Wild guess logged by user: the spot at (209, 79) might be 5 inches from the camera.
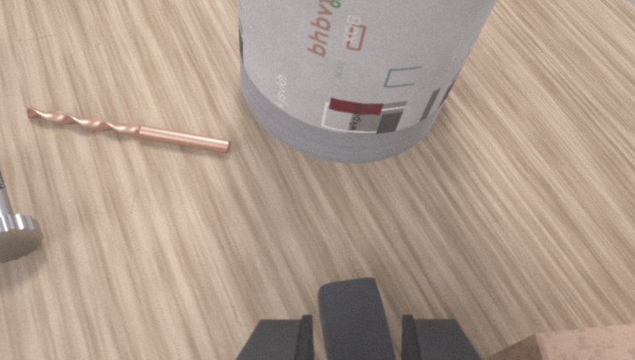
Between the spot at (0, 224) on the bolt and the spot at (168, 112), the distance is 2 inches.
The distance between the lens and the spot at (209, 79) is 6 inches.
